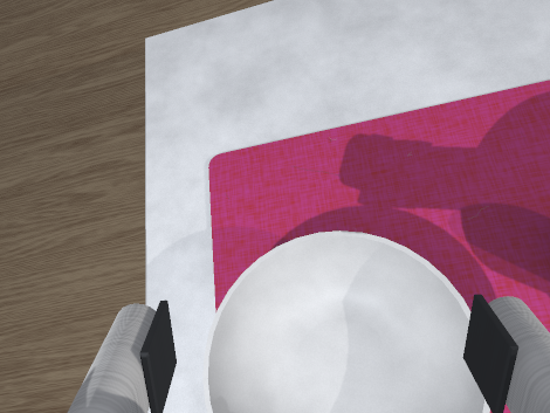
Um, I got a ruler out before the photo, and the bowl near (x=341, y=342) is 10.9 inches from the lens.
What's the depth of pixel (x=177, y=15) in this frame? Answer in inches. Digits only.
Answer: 69.4
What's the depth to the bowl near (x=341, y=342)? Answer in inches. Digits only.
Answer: 10.9
